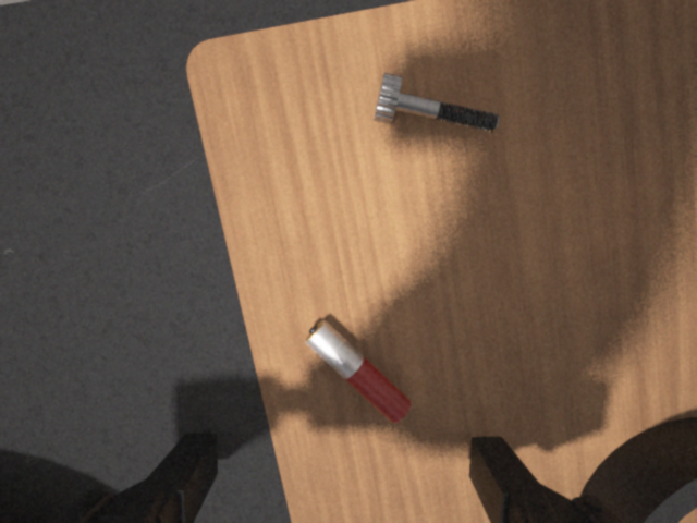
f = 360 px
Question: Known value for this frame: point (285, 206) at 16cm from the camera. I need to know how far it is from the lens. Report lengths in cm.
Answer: 16 cm.

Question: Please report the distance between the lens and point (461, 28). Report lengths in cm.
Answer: 15.2 cm.

